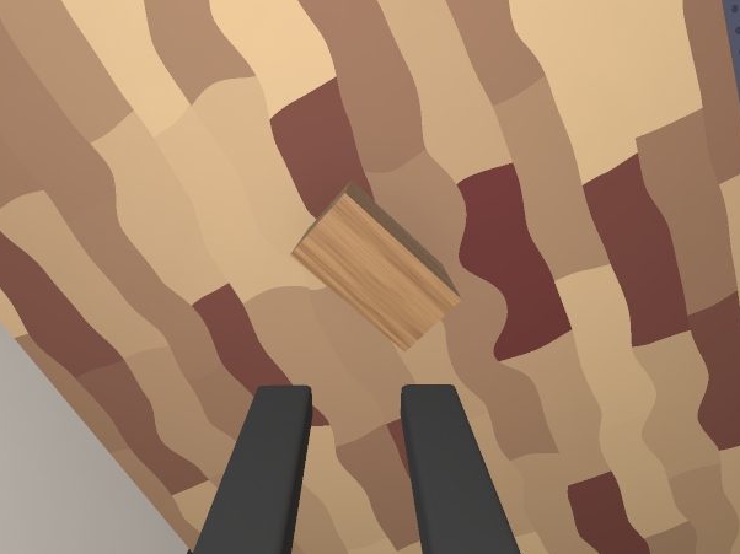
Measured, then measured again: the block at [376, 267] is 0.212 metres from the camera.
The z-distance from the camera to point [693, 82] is 0.241 metres.
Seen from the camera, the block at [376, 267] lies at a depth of 0.212 metres.
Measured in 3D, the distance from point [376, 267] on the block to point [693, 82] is 0.219 metres.
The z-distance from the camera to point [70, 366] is 0.307 metres.
